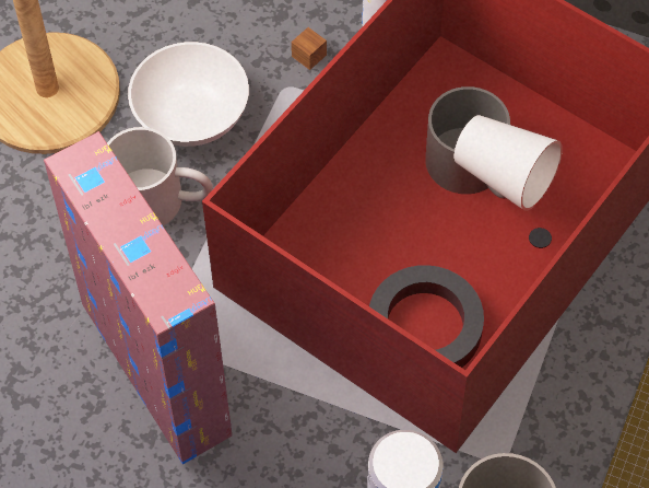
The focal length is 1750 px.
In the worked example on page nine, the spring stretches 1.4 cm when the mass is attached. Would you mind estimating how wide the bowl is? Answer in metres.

0.12m

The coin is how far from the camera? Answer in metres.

1.8m

